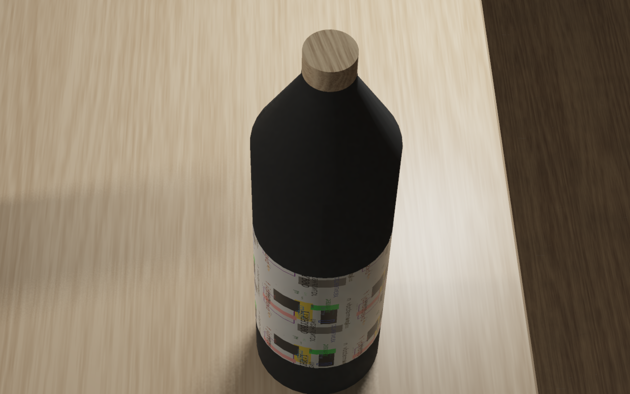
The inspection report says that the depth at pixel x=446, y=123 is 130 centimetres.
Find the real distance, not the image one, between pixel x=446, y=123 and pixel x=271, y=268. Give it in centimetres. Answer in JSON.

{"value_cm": 37.3}

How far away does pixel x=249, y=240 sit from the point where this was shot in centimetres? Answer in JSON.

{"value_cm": 121.5}

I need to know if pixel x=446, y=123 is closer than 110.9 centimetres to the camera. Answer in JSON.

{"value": false}

